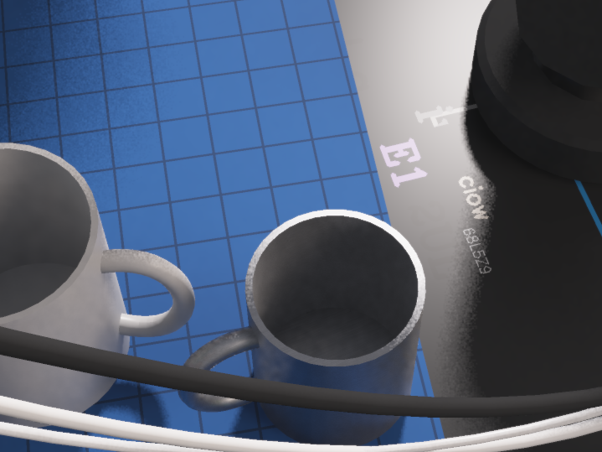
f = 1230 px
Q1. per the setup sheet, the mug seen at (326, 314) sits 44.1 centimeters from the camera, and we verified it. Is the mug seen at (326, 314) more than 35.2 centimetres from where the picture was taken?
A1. Yep.

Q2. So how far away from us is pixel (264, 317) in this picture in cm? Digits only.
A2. 41.7

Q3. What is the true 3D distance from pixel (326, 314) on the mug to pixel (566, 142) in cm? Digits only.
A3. 11.1

